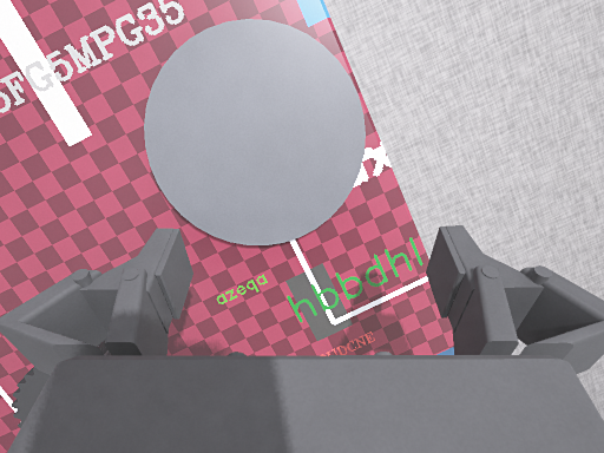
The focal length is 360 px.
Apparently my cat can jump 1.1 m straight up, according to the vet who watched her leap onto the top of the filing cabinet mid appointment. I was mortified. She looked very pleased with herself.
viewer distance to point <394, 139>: 1.1 m
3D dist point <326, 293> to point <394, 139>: 0.99 m
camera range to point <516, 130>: 1.12 m
